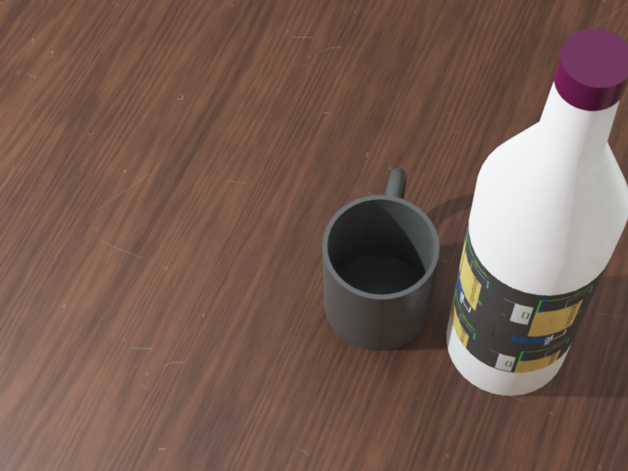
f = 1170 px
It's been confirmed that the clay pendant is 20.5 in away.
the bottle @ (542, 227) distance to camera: 21.8 in
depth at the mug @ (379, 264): 30.3 in
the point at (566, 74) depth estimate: 18.9 in
